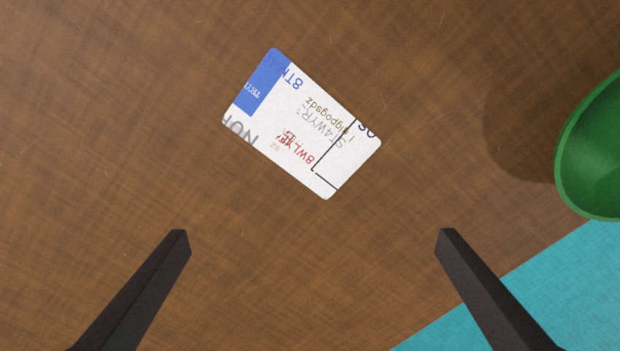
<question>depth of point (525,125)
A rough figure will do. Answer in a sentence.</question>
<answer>That's 16 cm.</answer>
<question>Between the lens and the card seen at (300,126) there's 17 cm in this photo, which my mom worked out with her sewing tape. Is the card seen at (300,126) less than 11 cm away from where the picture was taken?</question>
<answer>nope</answer>
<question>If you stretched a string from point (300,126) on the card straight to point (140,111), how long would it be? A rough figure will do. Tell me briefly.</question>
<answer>10 cm</answer>
